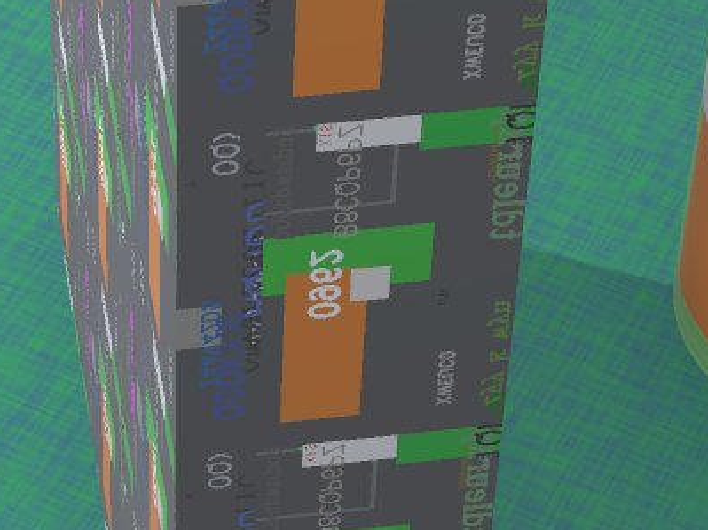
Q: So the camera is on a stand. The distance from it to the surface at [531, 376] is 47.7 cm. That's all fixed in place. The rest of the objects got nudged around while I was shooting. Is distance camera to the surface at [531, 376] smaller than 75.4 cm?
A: yep
